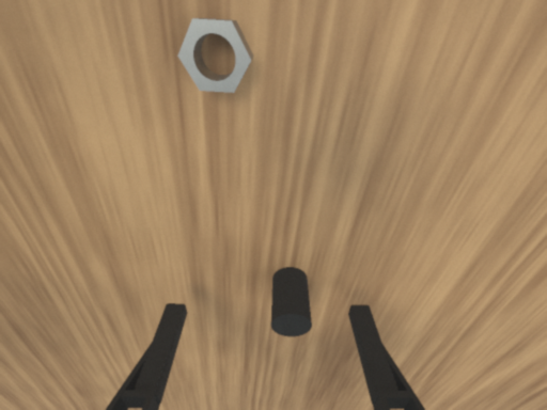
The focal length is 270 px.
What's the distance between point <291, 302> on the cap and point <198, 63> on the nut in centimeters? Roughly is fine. Roughly 9 centimeters.
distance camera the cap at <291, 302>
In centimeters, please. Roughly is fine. Around 11 centimeters.
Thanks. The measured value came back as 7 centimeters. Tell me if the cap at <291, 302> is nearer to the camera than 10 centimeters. Yes
